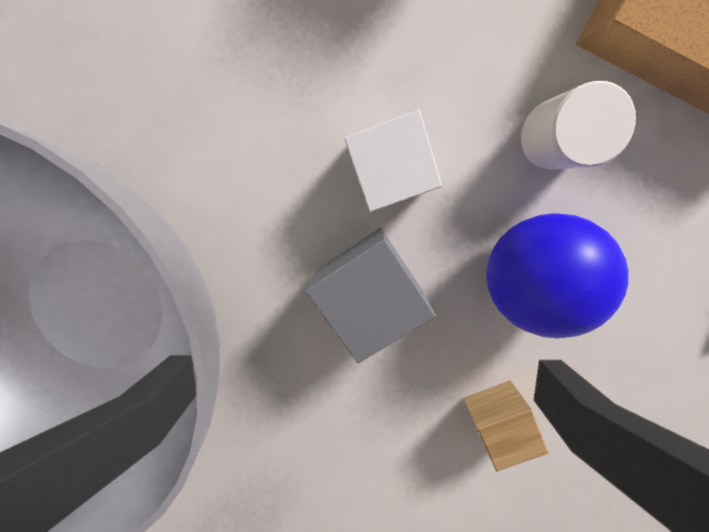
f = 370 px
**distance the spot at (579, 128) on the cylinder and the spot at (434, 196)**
About 7cm

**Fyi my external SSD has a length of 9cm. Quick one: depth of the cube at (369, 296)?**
About 16cm

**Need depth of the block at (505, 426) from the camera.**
About 19cm

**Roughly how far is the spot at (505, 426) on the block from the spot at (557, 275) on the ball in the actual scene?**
About 9cm

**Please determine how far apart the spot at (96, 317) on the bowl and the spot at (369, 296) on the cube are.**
About 16cm

